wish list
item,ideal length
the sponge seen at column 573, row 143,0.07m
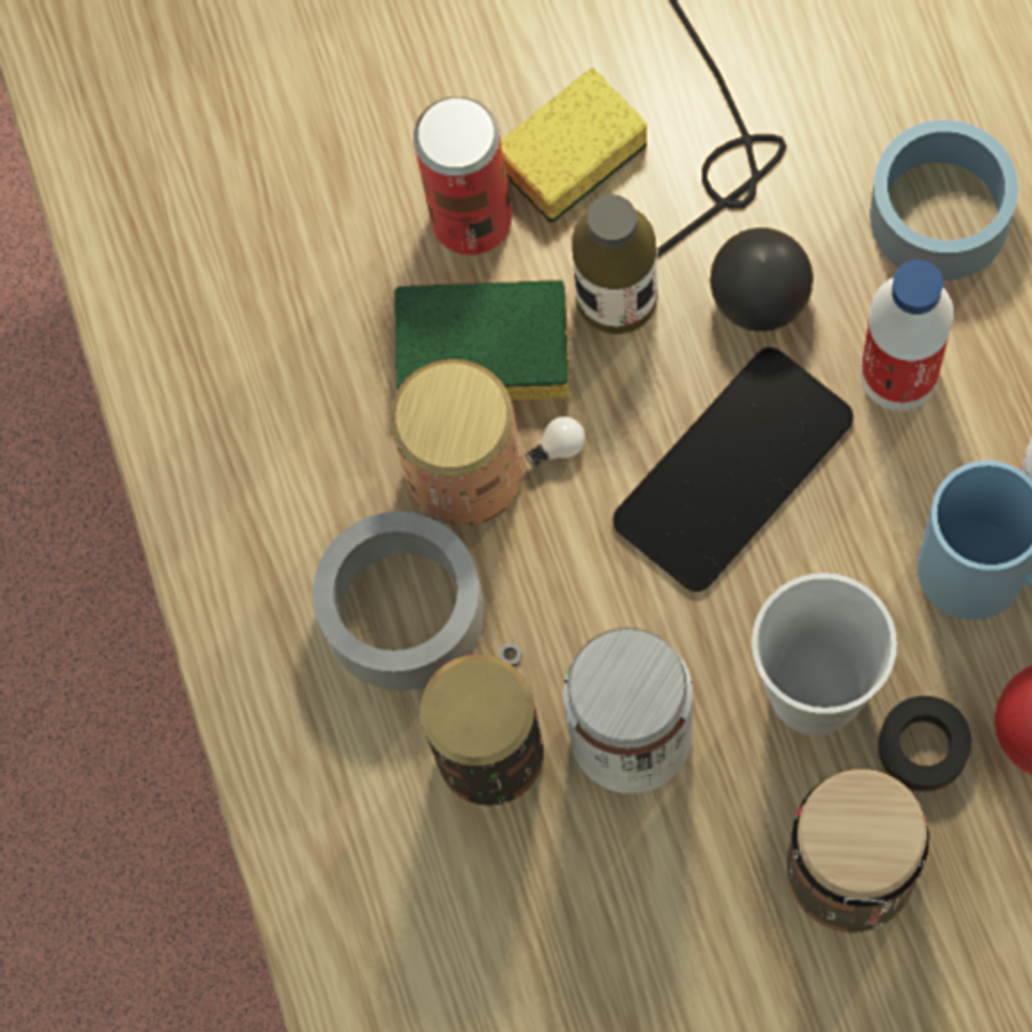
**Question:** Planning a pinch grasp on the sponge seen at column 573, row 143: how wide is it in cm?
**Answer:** 6 centimetres

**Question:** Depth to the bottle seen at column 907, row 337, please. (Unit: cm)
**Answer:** 172 centimetres

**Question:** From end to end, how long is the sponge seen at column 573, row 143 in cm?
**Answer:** 9 centimetres

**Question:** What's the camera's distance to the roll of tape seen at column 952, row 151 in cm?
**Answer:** 186 centimetres

